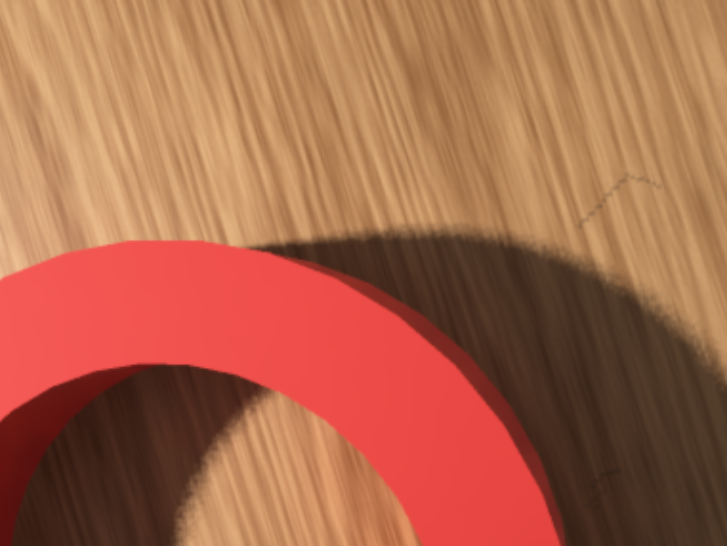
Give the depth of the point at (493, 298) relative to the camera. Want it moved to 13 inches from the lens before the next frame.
~5.1 inches

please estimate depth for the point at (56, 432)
~5.6 inches

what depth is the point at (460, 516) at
~4.2 inches

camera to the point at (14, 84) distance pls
~5.8 inches

